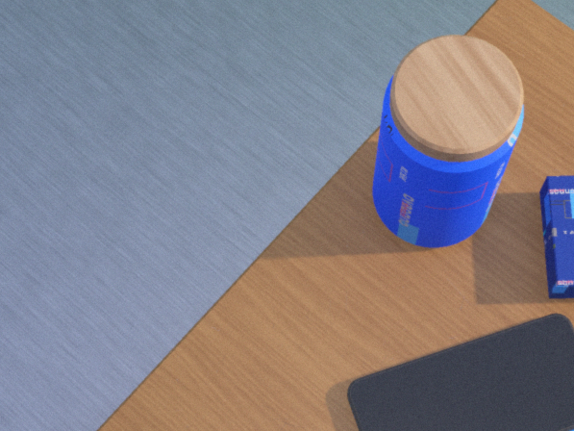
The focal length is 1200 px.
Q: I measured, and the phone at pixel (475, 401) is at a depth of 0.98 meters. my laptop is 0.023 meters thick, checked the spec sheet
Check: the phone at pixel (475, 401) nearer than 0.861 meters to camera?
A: No
